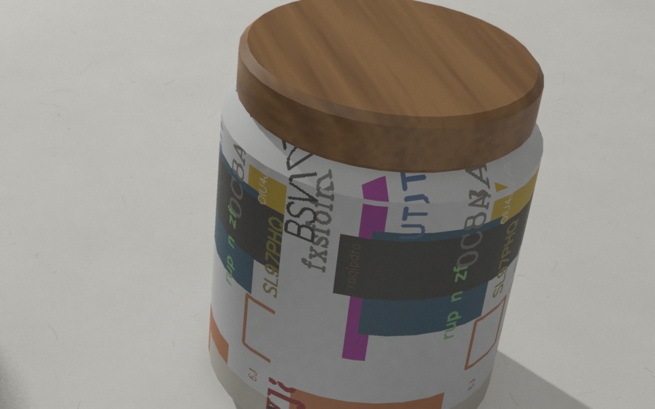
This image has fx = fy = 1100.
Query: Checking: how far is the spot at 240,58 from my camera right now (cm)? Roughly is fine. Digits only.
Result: 27
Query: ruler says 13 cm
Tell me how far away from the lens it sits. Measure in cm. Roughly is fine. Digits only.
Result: 13
